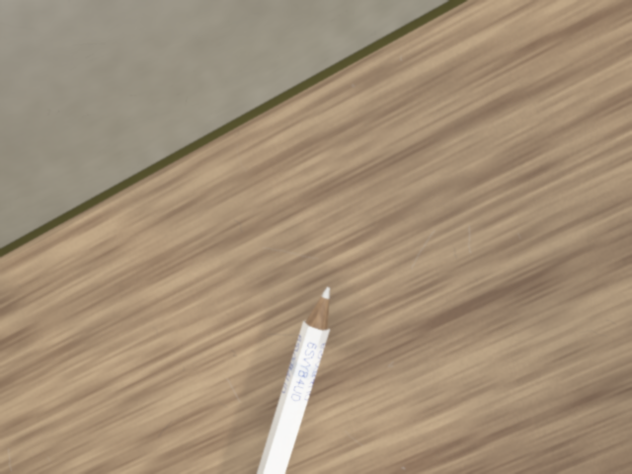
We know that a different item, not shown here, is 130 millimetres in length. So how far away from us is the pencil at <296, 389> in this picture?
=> around 153 millimetres
